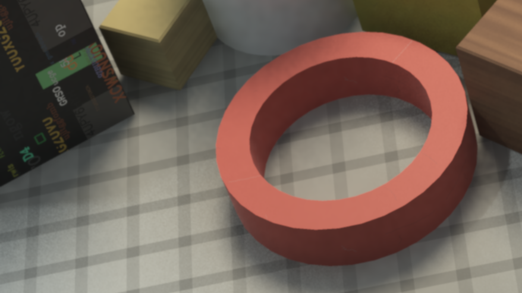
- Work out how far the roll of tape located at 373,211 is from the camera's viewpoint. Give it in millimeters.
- 725 millimeters
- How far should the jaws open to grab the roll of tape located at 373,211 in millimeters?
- 102 millimeters
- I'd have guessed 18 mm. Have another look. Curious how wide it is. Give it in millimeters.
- 102 millimeters
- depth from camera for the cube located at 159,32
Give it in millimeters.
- 808 millimeters
